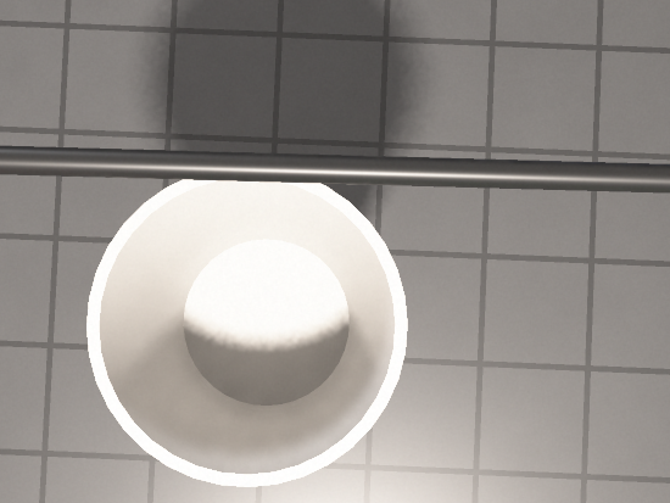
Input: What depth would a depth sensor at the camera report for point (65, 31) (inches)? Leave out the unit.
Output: 21.3
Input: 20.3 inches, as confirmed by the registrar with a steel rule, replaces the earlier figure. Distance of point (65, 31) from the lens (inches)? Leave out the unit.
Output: 20.3
